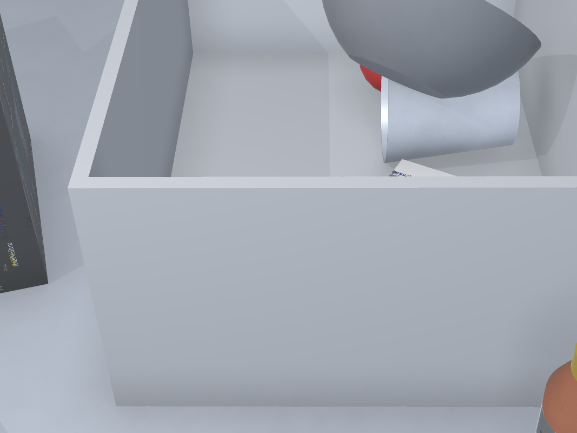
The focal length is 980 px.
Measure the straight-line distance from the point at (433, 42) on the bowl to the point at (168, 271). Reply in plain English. Taking depth into account, the point at (433, 42) on the bowl and the point at (168, 271) are 21.1 cm apart.
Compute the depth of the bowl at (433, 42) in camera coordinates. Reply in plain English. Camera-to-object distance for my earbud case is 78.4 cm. The z-distance from the camera to the bowl at (433, 42) is 58.3 cm.
